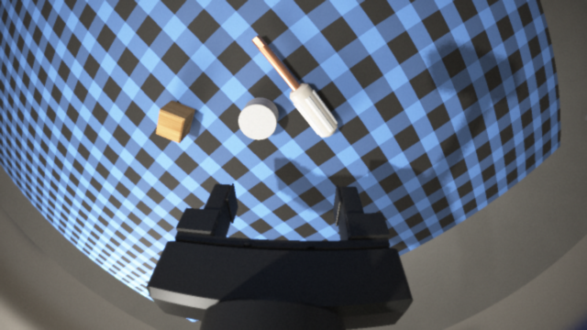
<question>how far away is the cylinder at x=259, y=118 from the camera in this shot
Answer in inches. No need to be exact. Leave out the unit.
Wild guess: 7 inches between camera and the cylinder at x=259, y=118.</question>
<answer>8</answer>
